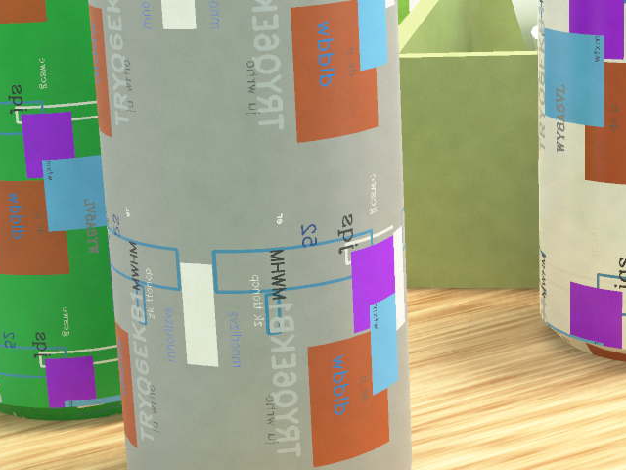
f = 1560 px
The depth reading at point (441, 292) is 50.1 cm.
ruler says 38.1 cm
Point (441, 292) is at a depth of 38.1 cm.
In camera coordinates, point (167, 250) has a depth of 24.3 cm.
